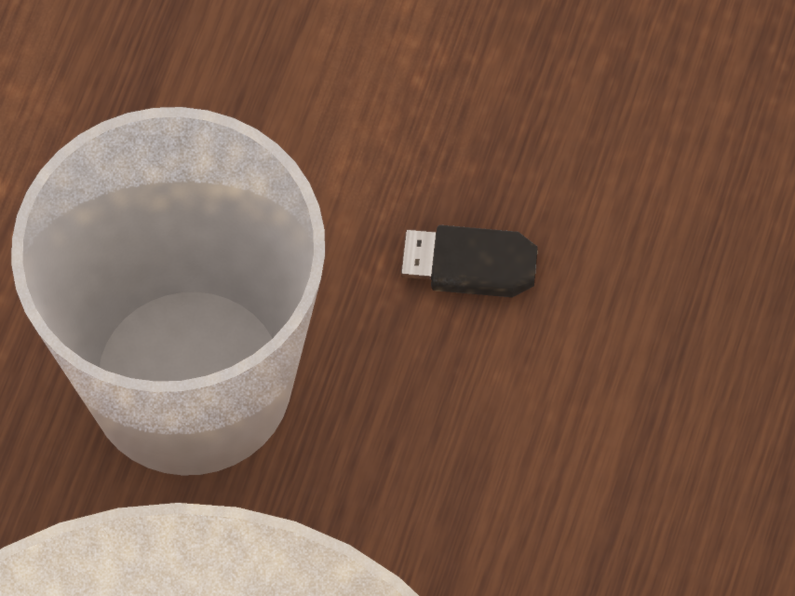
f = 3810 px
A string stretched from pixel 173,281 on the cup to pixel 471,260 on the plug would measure 8.7 cm.
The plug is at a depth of 110.7 cm.
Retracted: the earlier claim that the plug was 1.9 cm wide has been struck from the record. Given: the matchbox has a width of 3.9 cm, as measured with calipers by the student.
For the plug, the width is 2 cm.
